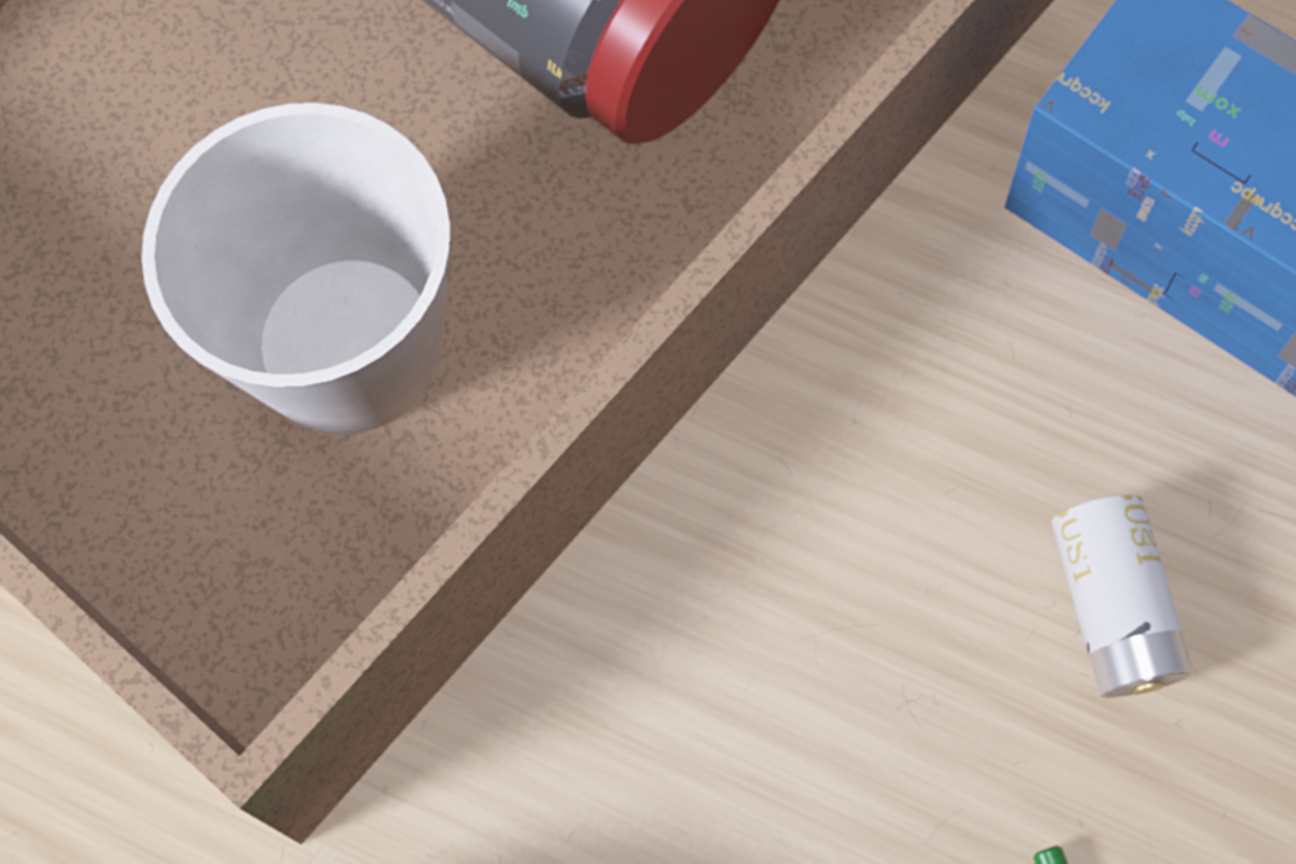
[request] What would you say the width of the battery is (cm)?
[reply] 2.6 cm
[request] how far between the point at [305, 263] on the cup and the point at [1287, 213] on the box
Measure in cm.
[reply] 27.9 cm
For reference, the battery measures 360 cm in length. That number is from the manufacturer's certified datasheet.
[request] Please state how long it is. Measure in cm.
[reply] That 360 cm doesn't fit this picture. I'd estimate 5.2 cm.
